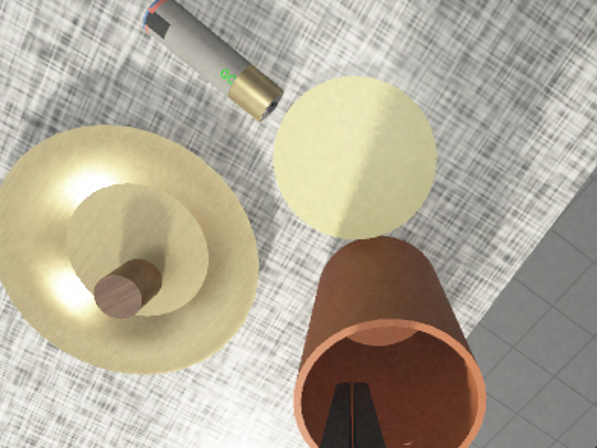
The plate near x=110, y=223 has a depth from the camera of 255 millimetres.
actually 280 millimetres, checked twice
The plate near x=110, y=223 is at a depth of 280 millimetres.
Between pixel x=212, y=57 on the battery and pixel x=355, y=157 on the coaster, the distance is 96 millimetres.
